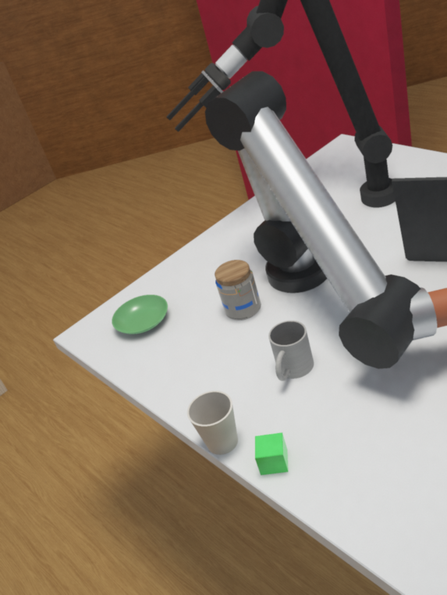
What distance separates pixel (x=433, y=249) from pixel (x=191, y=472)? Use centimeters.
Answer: about 102.3 centimeters
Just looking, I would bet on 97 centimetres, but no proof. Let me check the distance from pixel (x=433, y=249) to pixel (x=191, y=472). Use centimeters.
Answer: about 102.3 centimeters
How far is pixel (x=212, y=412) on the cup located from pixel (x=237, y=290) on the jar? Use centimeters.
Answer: about 28.4 centimeters
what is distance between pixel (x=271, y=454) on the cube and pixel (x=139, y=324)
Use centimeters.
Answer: about 51.2 centimeters
